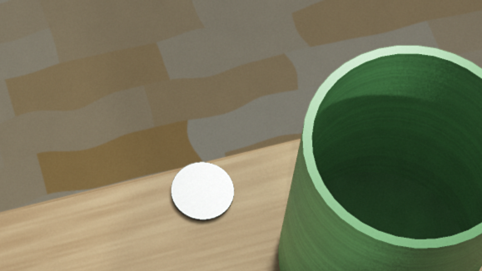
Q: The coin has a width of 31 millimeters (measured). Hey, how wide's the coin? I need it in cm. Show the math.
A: Physical size ≈ 3.1 cm, as given
So the width is 3.1 cm.
